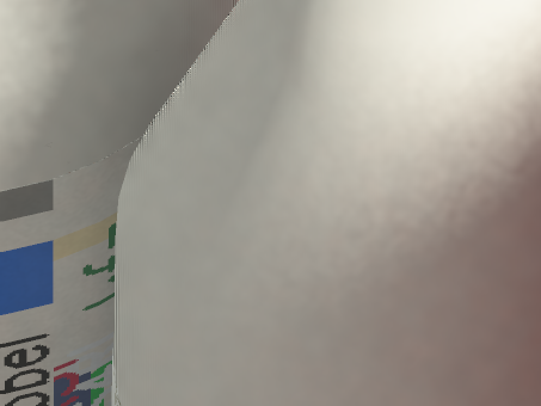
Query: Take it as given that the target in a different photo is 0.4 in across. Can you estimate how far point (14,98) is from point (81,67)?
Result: ~0.3 in
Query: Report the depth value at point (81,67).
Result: ~20.1 in
